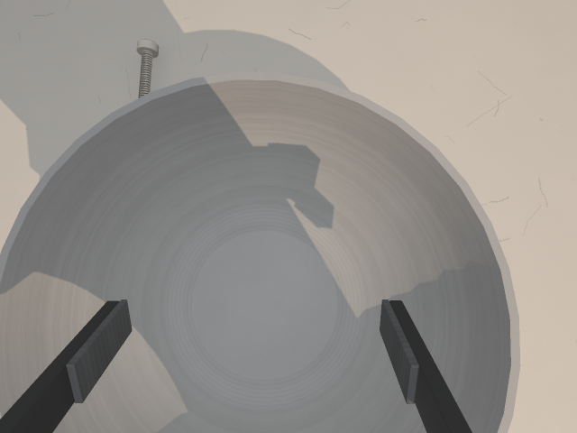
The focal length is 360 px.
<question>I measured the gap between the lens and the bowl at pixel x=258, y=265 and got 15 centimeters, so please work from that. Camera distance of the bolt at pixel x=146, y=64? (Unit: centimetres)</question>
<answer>16 centimeters.</answer>
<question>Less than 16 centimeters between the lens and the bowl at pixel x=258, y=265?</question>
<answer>Yes.</answer>
